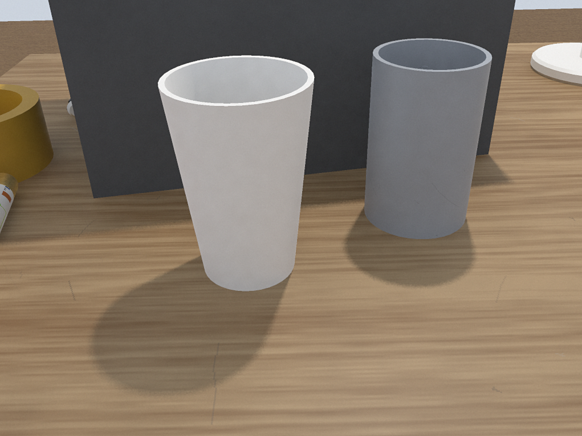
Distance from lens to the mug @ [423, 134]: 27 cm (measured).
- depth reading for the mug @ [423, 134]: 27 cm
